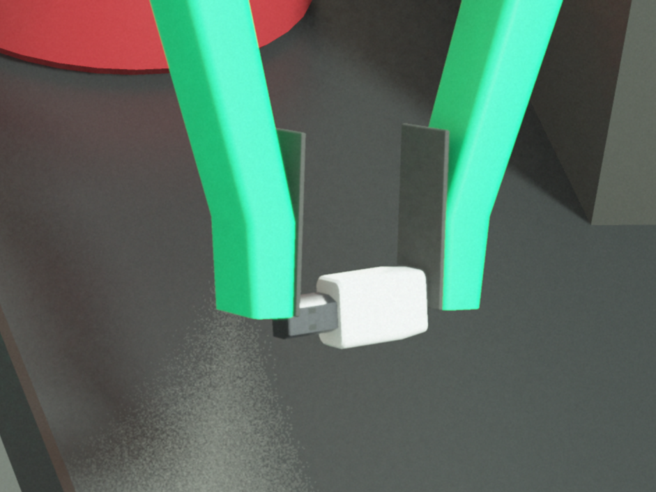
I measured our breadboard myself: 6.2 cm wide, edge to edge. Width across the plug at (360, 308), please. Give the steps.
Depth ≈ 76.3 cm
Edges: (343, 272), (354, 345)
Span in pixels = sqrt((354 - 343)^2 + (345 - 272)^2) = 74 px
Focal length ≈ 3630 px
Physical span = depth * span in pixels / focal length = 76.3 * 74 / 3630 = 1.6 cm
